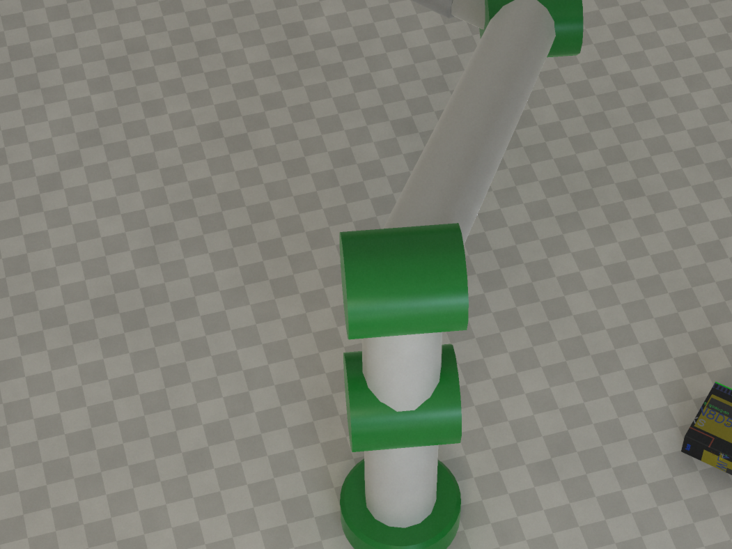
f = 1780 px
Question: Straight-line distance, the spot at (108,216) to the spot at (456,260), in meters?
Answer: About 0.64 m

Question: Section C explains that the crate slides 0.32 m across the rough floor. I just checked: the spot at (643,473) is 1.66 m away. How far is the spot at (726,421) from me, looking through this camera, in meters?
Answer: About 1.66 m

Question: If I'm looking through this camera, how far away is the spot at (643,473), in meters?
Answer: 1.66 m

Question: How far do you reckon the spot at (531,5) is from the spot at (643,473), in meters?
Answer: About 0.45 m

